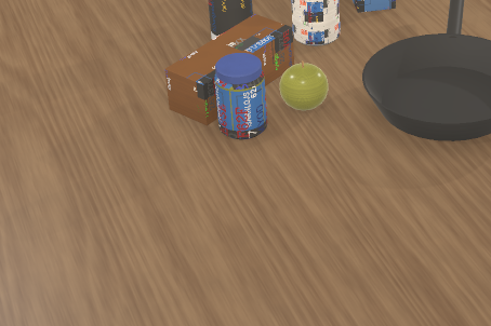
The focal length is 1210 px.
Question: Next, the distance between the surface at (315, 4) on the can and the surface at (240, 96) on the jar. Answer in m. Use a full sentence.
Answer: Measured in 3D, the distance from the surface at (315, 4) on the can to the surface at (240, 96) on the jar is 0.27m.

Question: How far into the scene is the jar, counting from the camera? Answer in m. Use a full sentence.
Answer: The camera sees the jar at a depth of 1.62m.

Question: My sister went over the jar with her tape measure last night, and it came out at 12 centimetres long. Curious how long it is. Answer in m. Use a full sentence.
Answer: The true length of the jar, not its pixel size, is 0.12m.

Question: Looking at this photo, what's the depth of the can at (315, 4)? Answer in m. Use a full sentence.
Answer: In camera coordinates, the can at (315, 4) has a depth of 1.89m.

